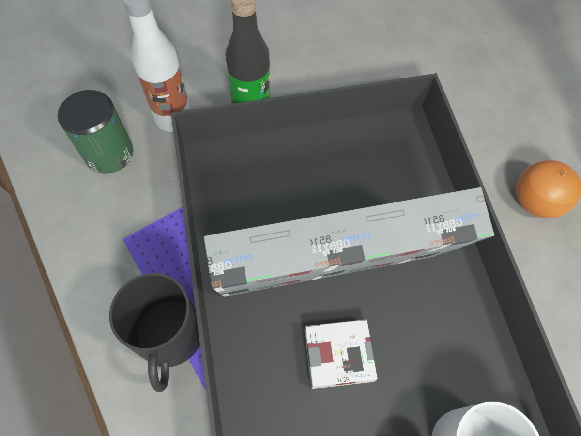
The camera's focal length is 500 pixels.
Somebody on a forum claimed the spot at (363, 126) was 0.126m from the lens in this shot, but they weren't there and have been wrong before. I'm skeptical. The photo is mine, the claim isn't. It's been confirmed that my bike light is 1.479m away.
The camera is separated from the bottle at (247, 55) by 0.65m.
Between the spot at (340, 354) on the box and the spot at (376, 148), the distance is 0.329m.
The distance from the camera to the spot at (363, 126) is 0.794m.
